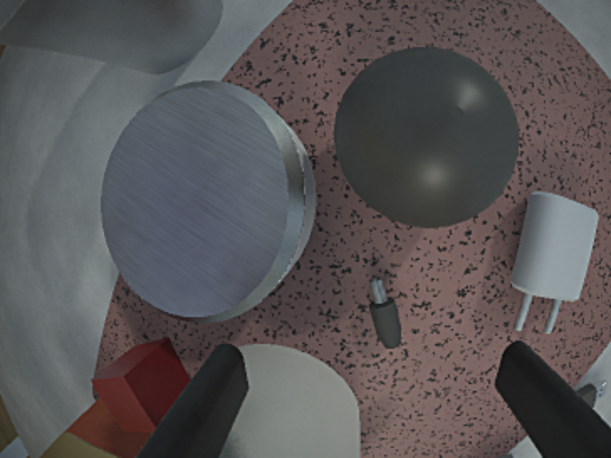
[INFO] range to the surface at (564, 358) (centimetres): 10.4
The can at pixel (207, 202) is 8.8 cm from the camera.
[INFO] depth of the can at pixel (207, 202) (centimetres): 8.8
